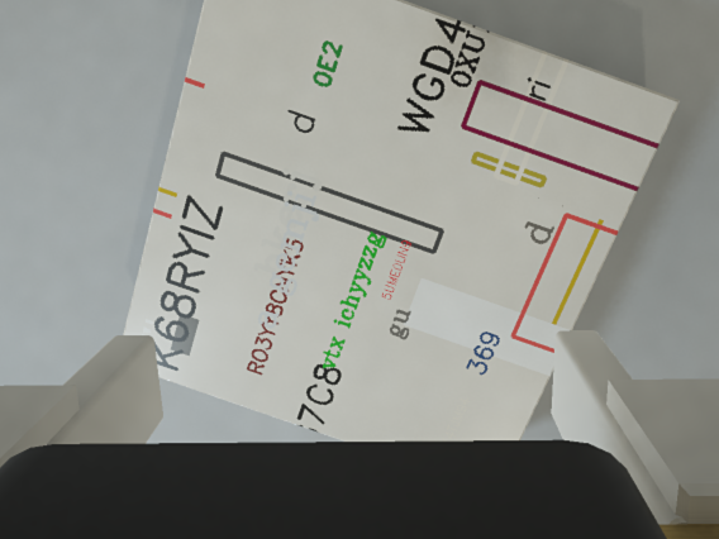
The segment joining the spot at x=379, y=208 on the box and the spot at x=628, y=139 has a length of 3.1 inches.
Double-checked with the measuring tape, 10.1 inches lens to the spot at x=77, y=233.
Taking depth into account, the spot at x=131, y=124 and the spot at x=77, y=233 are 2 inches apart.
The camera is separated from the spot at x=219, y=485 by 2.4 inches.
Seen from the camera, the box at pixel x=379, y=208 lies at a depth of 8.1 inches.
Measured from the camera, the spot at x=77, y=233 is 10.1 inches away.
